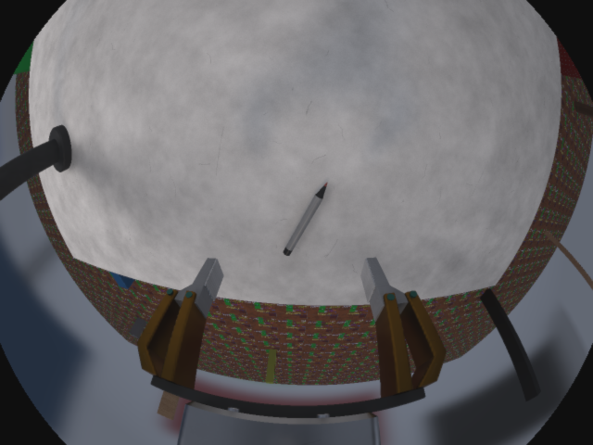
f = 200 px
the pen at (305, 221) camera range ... 217 mm.
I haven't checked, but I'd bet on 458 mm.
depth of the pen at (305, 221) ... 217 mm.
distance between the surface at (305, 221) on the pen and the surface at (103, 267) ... 515 mm.
